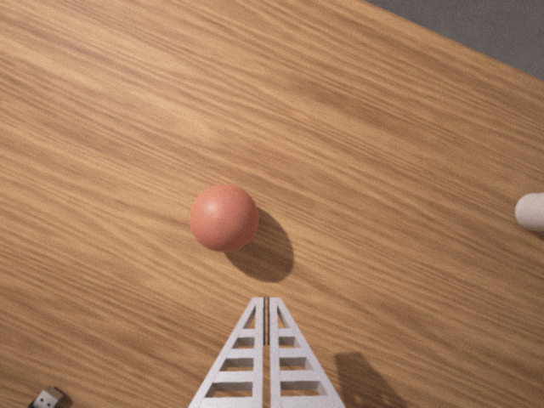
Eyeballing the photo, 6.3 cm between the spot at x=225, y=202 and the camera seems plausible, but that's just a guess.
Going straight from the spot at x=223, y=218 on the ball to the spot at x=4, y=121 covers 16.9 cm.
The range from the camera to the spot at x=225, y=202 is 12.9 cm.
